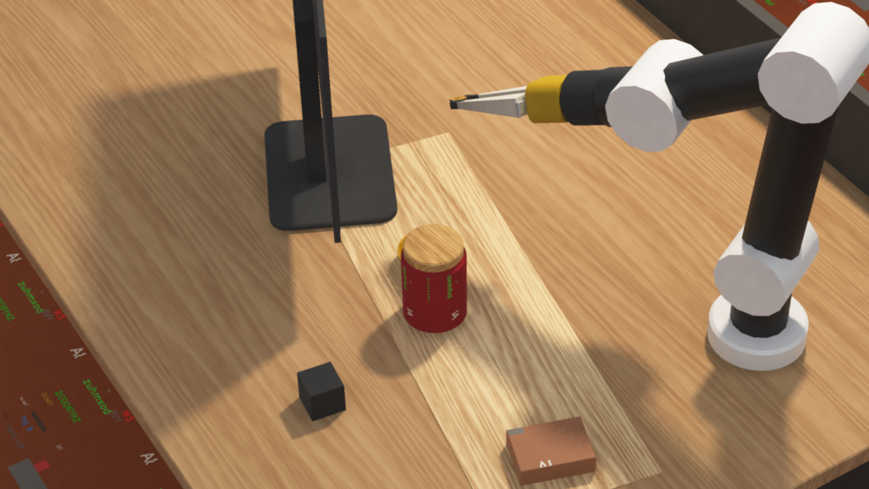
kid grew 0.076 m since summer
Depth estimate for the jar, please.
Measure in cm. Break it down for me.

True size ≈ 13.6 cm
Edges: (433, 224), (434, 332)
Apparent size = √((434 − 433)² + (332 − 224)²) = 108 px
Focal length ≈ 1960 px
Depth = focal length × true size ÷ apparent size = 1960 × 13.6 ÷ 108 = 246.8 cm
